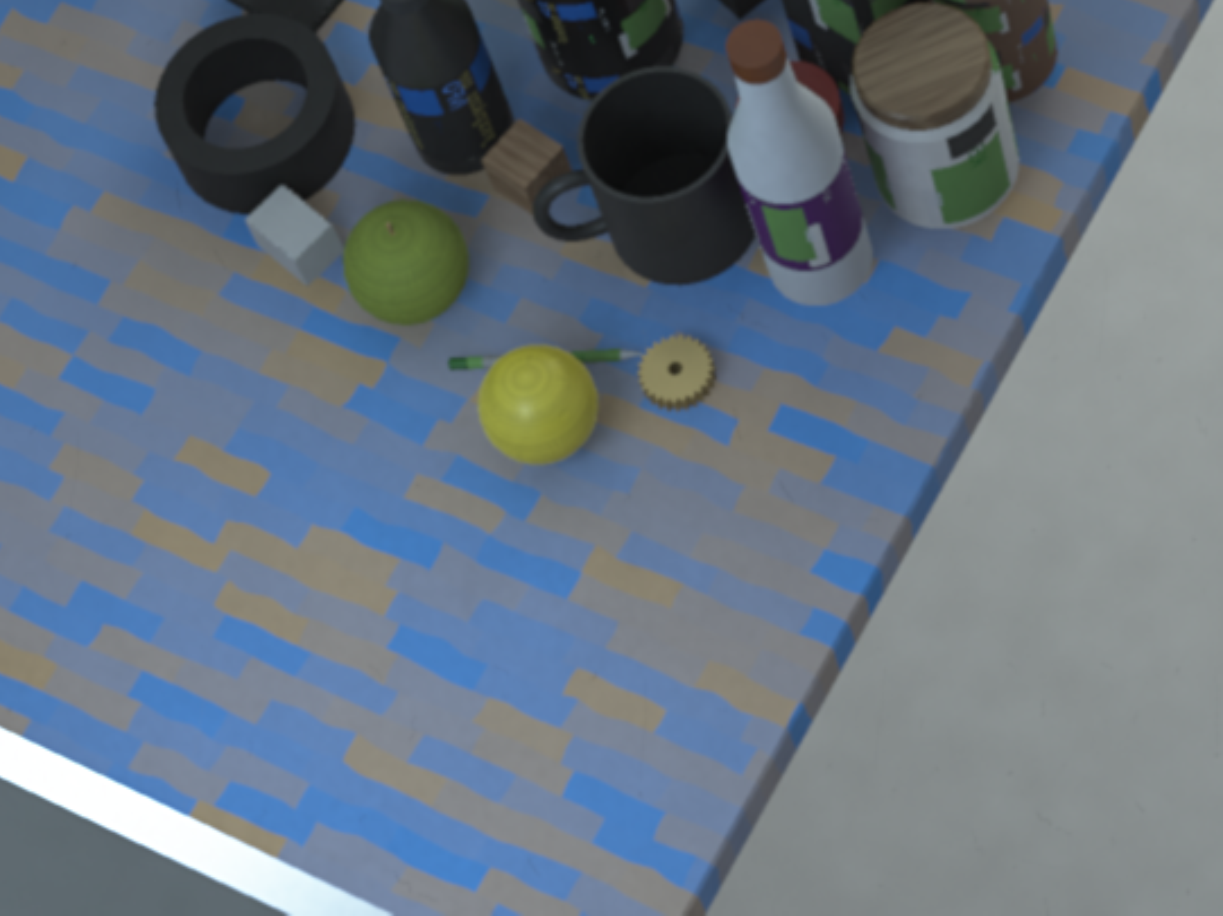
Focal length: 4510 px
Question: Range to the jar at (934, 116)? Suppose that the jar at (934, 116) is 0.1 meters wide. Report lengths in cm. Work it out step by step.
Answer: True size = 10.0 cm (given)
Endpoints: (861, 133), (1004, 98)
Size in the image = √((1004 - 861)² + (133 - 98)²) = 147 px
Distance = focal length × true size / size in the image = 4510 × 10.0 / 147 = 306.8 cm
